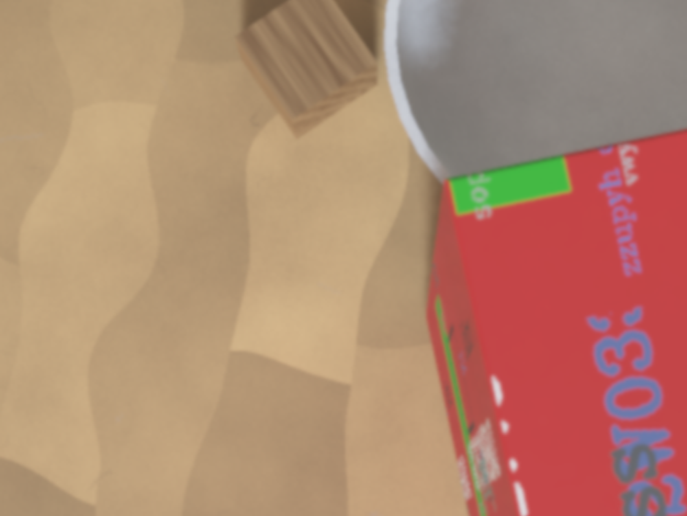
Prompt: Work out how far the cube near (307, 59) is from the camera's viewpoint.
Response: Approx. 56.7 cm.

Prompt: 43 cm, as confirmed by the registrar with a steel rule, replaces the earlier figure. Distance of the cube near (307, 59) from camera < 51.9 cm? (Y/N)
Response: Y.

